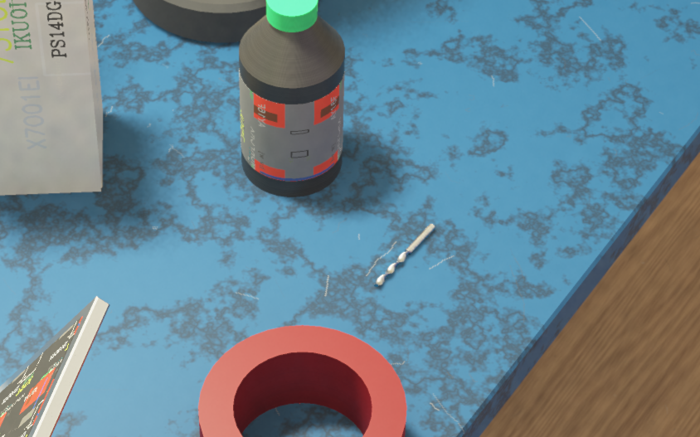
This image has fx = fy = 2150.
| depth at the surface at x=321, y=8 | 1.5 metres |
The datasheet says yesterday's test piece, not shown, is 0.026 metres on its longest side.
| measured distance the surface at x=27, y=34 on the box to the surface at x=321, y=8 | 0.3 metres |
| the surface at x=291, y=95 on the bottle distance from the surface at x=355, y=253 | 0.1 metres |
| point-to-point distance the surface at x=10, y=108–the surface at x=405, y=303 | 0.3 metres |
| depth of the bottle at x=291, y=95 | 1.3 metres |
